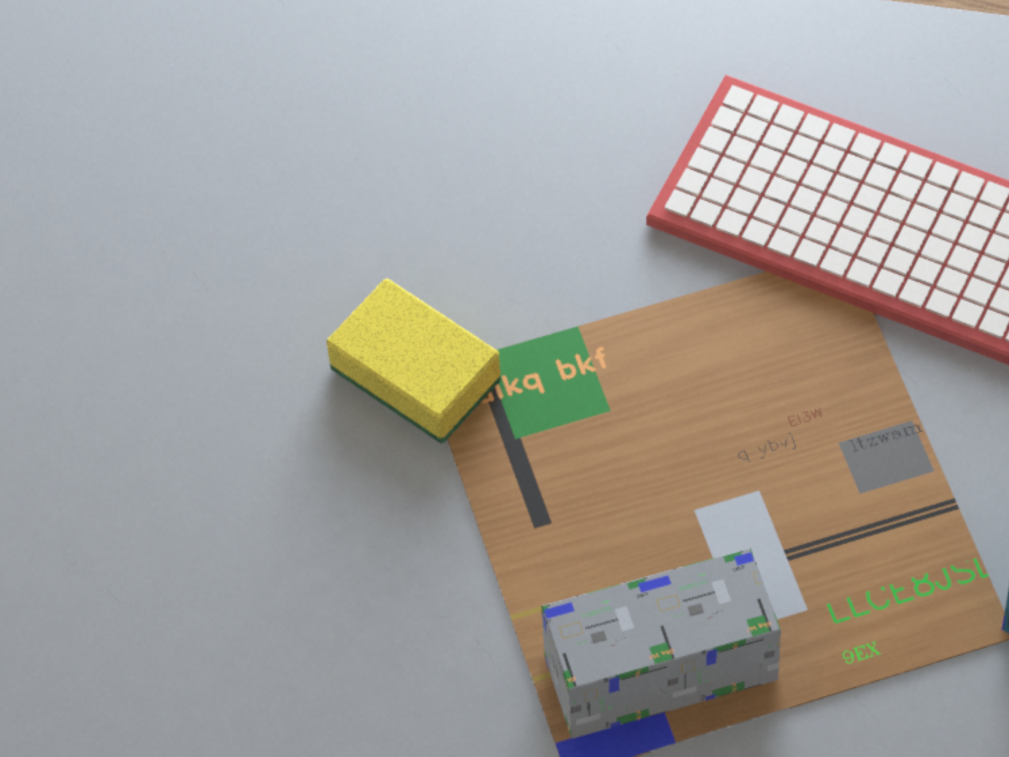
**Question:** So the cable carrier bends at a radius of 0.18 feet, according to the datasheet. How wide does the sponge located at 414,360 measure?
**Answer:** 0.2 feet

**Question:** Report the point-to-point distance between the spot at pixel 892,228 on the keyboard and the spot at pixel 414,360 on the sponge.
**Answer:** 1.1 feet

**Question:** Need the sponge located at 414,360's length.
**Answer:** 0.3 feet

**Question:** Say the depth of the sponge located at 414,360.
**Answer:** 7.6 feet

